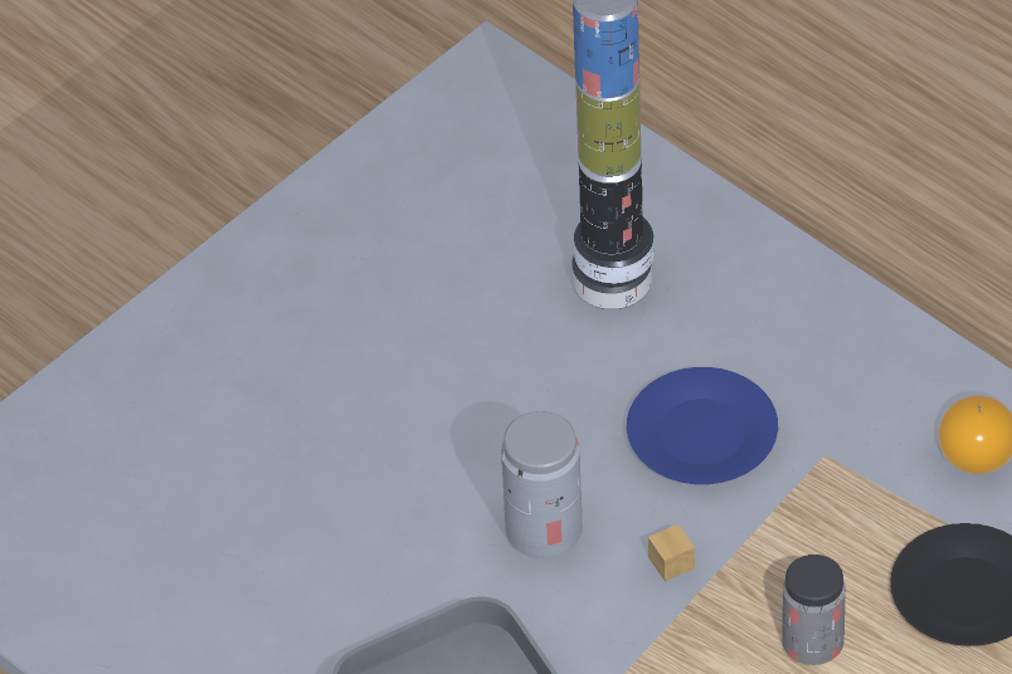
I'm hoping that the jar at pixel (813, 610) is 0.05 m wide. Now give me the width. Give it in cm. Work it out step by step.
Depth: about 499.4 cm
Opposite edges: (784, 609), (844, 610)
Apparent size = sqrt((844 - 784)^2 + (610 - 609)^2) = 60 px
Focal length: about 5020 px
True size = depth * apparent size / focal length = 499.4 * 60 / 5020 = 6.0 cm
